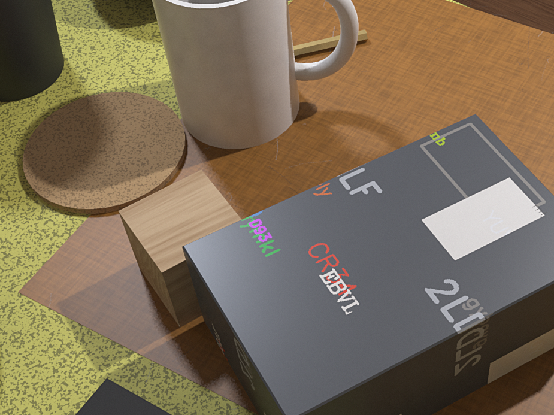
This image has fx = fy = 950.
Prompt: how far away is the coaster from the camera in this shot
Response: Estimated at 53.5 cm.

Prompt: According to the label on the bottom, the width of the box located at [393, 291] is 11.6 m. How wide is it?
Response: That 11.6 m doesn't fit this picture. I'd estimate 11.6 cm.

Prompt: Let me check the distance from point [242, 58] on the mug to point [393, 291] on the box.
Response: Estimated: 16.4 cm.

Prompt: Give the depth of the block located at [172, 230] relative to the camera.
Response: 44.5 cm or so.

